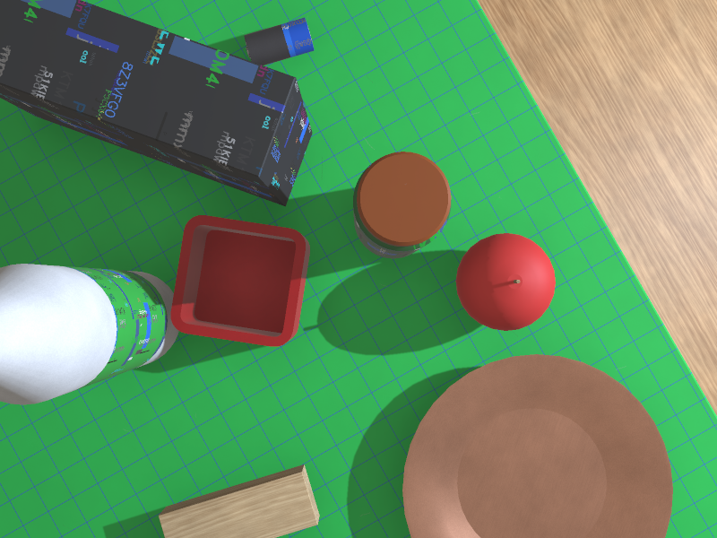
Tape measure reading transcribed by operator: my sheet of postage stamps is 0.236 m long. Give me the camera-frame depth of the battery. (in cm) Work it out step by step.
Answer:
Physical size ≈ 5.0 cm
Opposite edges: (248, 51), (310, 33)
Size in the image = √((310 - 248)² + (51 - 33)²) = 65 px
Focal length ≈ 710 px
Depth = focal length × physical size / size in the image = 710 × 5.0 / 65 = 54.6 cm
